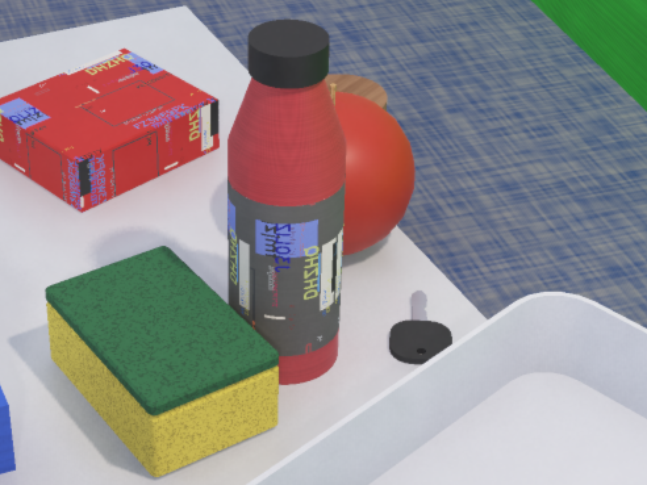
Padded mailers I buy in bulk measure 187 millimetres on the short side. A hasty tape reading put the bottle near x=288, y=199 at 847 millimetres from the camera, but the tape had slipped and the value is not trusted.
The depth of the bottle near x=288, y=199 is 587 millimetres.
